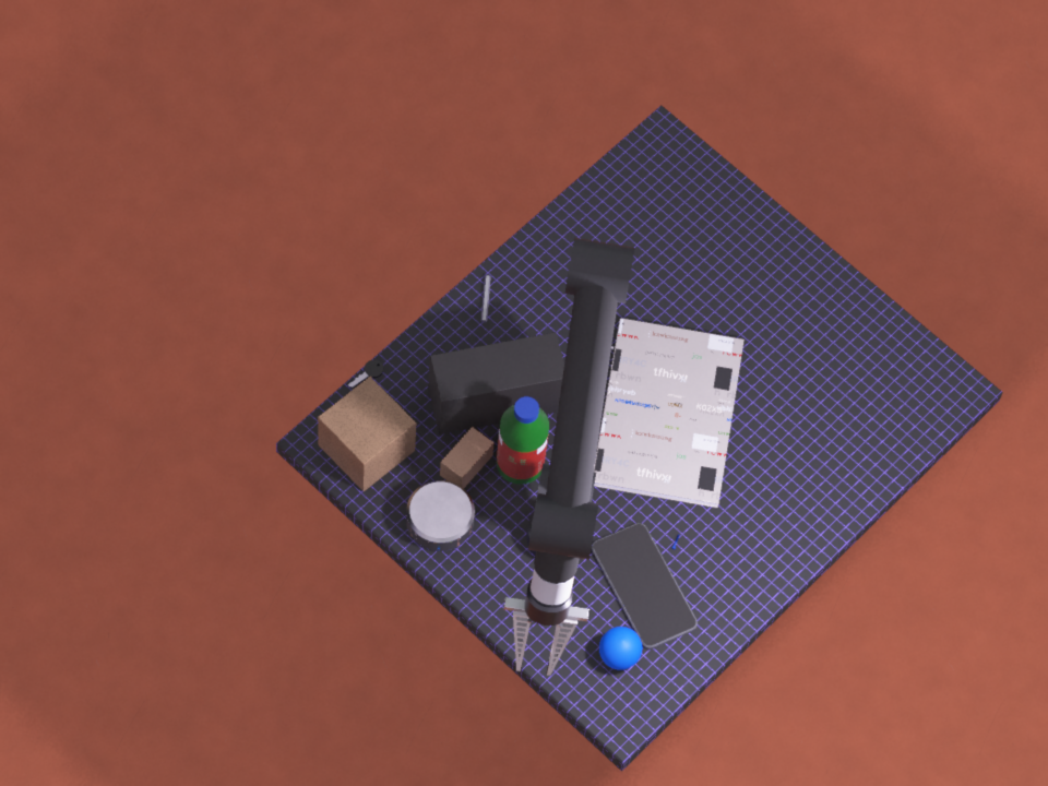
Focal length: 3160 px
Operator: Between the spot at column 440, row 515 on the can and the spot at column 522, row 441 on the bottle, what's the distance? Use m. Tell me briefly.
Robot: approx 0.14 metres
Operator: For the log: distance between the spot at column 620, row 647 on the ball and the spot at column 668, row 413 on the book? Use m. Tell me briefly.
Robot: Approximately 0.35 metres.
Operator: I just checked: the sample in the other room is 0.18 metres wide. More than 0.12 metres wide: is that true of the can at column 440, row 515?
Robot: No
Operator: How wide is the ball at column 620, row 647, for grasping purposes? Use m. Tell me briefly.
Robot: I'd estimate 0.05 metres.
